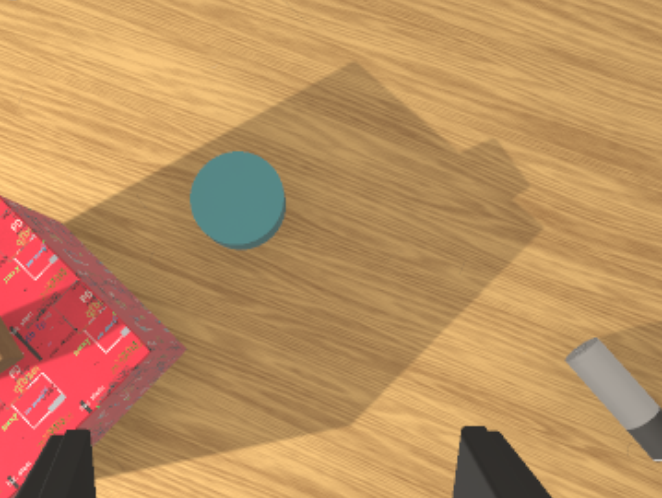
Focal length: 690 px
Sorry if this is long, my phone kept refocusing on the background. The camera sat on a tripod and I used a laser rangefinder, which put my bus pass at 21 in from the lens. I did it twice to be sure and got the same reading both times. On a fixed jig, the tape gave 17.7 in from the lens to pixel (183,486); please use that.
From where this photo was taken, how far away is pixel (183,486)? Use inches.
In camera coordinates, pixel (183,486) has a depth of 17.7 in.

